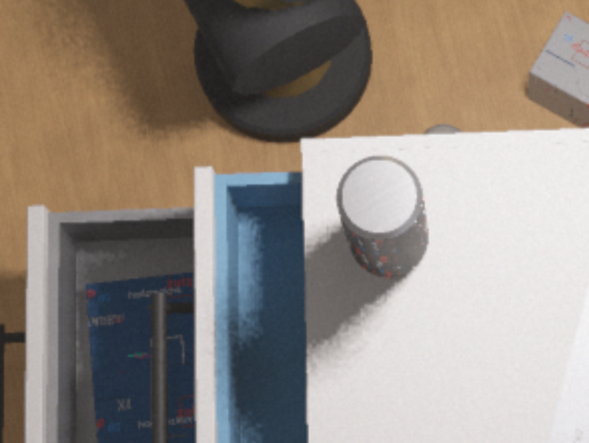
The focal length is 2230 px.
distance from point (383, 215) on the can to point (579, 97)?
0.42 m
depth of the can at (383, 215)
1.35 m
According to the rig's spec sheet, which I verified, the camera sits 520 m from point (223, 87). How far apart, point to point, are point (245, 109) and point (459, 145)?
0.34 m
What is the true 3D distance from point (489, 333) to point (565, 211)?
0.1 m
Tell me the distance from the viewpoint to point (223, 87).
Roughly 1.8 m. The 520 m figure must have the wrong number or unit.
